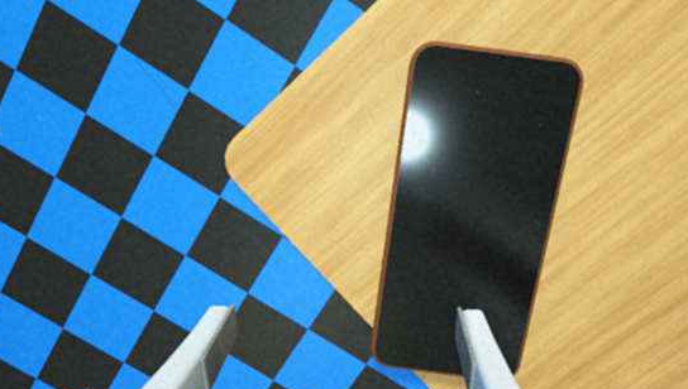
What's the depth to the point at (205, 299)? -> Roughly 0.226 m from the viewpoint.
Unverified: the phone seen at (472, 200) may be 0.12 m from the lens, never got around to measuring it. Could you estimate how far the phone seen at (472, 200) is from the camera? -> It's 0.195 m away.
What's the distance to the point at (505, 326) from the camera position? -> Roughly 0.203 m from the viewpoint.
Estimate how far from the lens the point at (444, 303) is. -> Estimated at 0.204 m.
